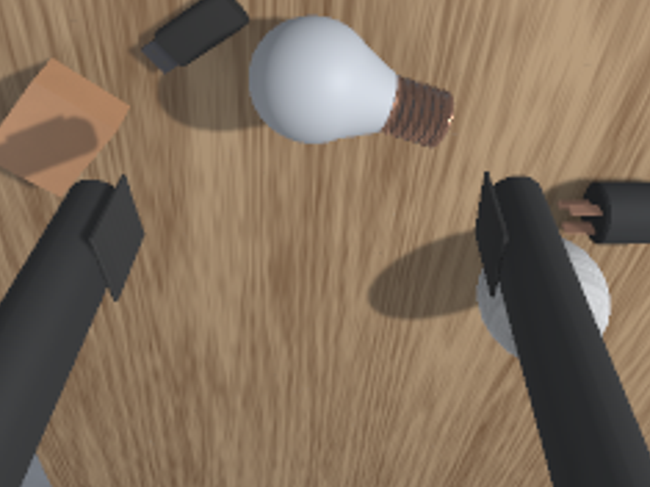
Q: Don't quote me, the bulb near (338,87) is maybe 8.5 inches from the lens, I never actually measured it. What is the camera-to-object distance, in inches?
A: 7.6
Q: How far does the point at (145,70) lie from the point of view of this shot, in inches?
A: 9.4
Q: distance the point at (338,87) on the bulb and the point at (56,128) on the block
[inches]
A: 5
